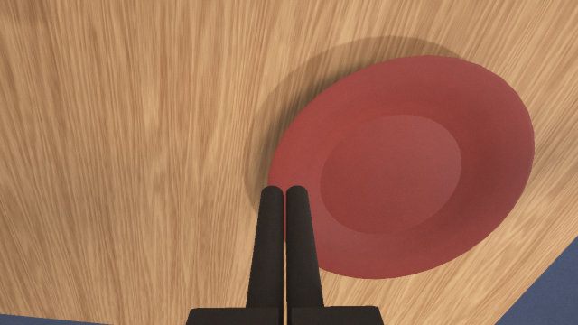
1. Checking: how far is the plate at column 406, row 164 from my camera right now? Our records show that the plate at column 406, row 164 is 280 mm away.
280 mm.
